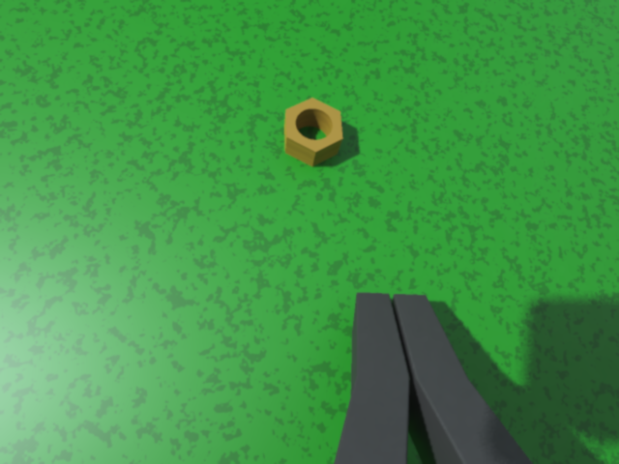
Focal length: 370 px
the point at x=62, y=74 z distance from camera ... 113mm
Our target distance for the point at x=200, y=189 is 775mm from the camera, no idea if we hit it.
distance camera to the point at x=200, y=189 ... 106mm
